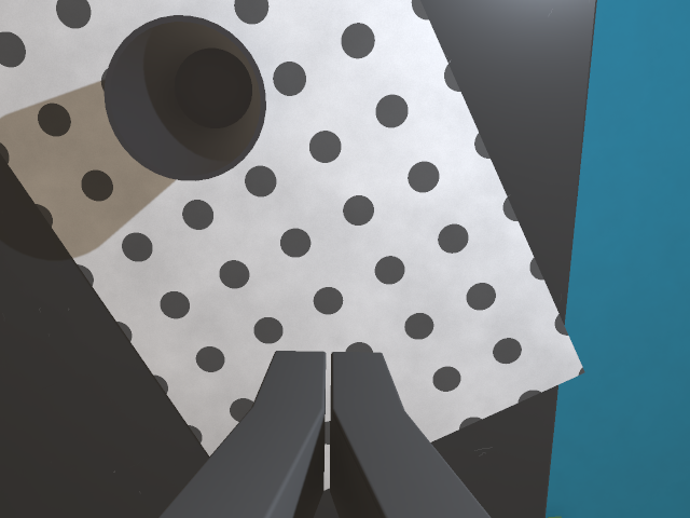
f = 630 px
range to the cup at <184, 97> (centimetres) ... 42
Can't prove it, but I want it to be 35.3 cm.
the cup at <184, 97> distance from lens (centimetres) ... 42
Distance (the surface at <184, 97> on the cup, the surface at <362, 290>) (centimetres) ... 18.6
